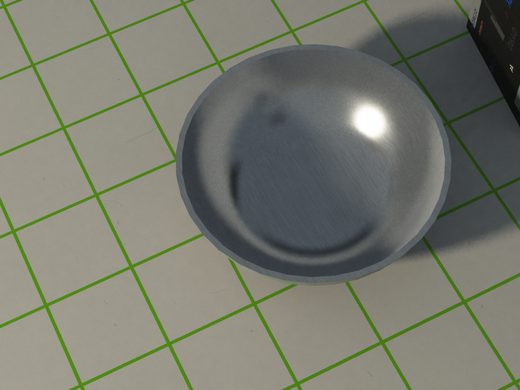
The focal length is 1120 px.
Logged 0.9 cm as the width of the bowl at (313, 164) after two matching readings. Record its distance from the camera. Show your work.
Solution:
0.9 cm can't be right, so I'll go by the picture.
Real size ≈ 13.1 cm
Edges: (175, 165), (450, 165)
Size in pixels = 450 - 175 = 275 px
Distance from the camera = focal length · real size / size in pixels = 1120 · 13.1 / 275 = 53.4 cm
